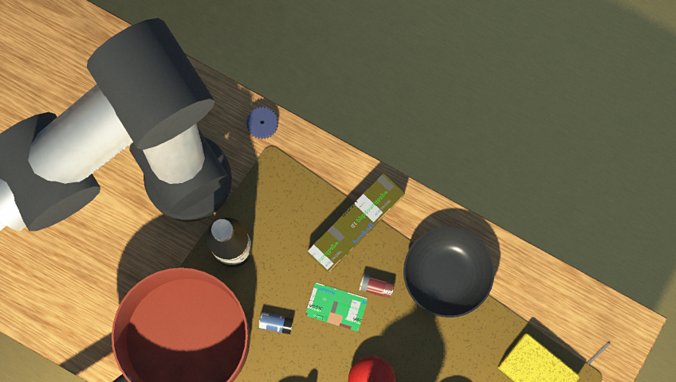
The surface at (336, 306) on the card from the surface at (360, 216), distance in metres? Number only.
0.15
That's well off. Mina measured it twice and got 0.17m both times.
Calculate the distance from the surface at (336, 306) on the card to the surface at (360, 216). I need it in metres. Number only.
0.17
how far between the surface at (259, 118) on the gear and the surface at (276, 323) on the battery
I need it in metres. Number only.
0.38
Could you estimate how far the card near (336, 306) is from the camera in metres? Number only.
2.46
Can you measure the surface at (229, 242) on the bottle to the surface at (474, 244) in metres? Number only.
0.47
